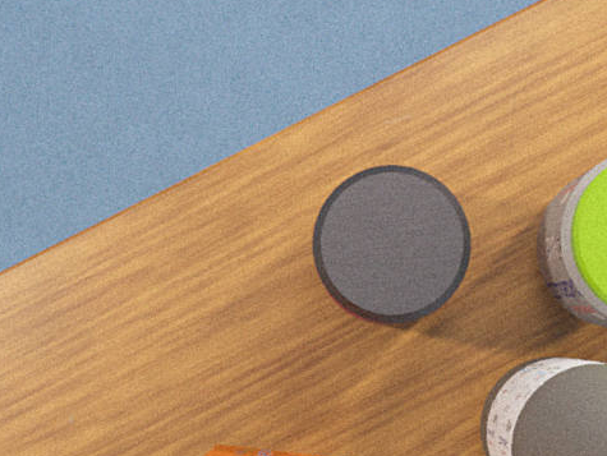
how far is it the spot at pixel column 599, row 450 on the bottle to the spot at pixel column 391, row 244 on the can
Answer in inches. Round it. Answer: Roughly 7 in.
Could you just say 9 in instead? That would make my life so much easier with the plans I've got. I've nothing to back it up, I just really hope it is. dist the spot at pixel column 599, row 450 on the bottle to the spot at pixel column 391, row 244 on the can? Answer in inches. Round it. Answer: Somewhere around 7 in.
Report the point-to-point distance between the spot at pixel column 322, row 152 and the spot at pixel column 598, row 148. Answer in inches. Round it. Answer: Around 6 in.
